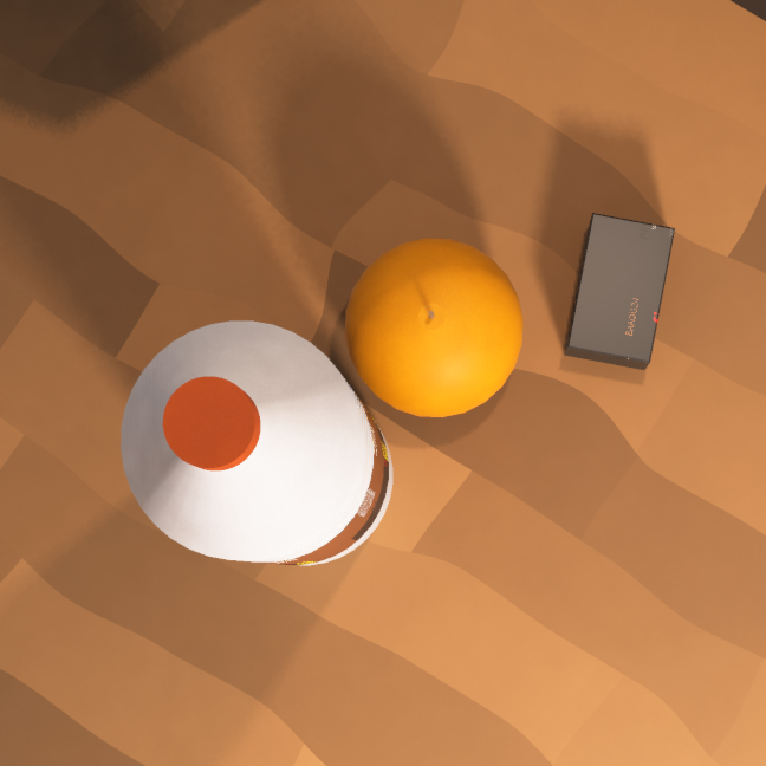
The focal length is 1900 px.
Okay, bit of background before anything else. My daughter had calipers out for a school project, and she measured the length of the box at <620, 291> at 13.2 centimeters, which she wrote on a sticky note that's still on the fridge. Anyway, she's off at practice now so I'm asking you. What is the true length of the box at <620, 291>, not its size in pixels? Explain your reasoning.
True size = 13.2 cm (from the question)
Answer: 13.2 cm
